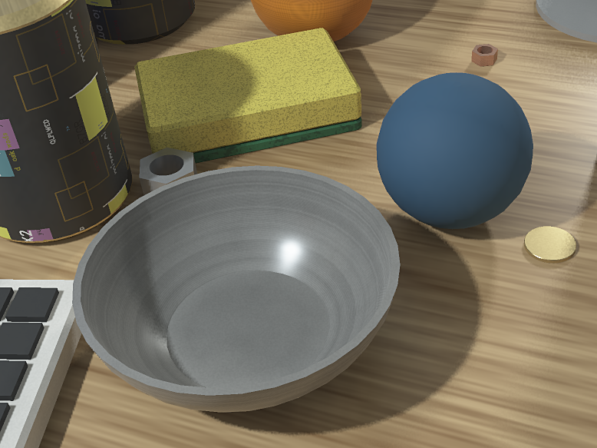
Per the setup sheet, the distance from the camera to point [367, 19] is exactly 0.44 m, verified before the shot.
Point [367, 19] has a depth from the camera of 0.44 m.
